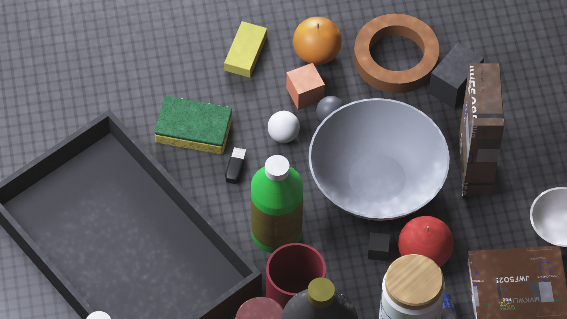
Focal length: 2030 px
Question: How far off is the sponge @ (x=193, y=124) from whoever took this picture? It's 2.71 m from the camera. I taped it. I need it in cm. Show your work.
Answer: Distance = 271.0 cm (your figure)
No estimate is needed, so the answer is 271.0 cm.
